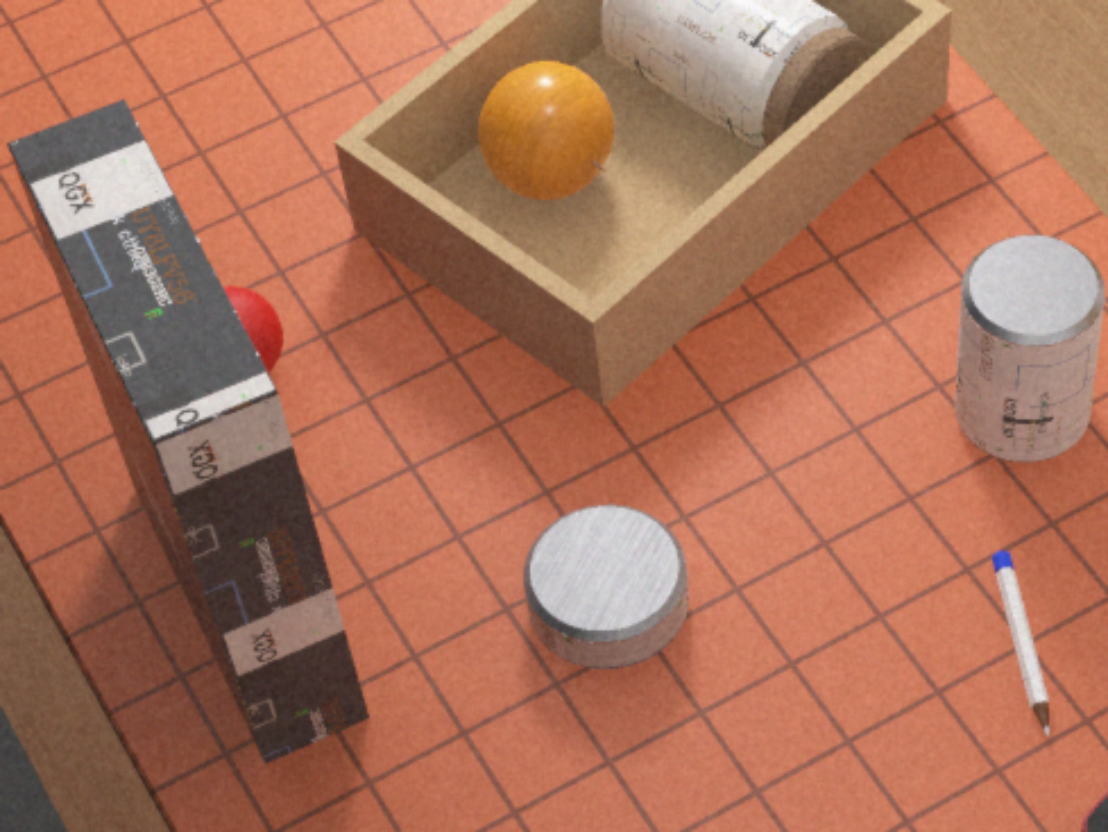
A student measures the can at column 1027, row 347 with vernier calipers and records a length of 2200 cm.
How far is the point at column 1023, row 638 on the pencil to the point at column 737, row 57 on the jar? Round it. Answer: 38 cm
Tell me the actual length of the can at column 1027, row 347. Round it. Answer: It looks closer to 12 cm, so I'd double-check that 2200 cm.
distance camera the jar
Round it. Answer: 156 cm
